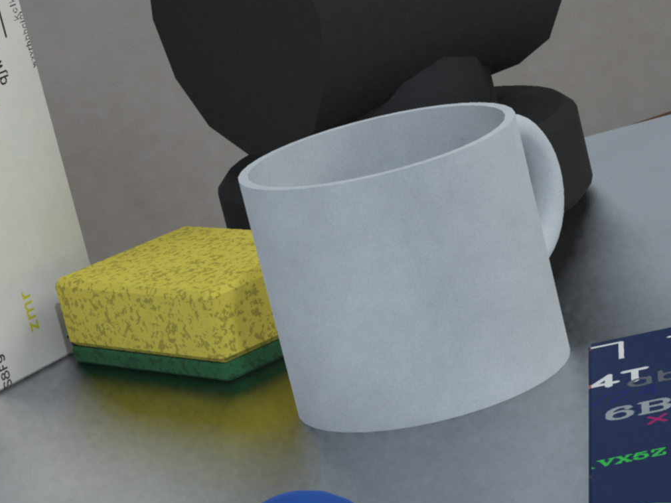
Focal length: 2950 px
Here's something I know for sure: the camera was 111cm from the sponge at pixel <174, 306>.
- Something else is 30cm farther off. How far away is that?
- 141cm
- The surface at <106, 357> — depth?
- 116cm
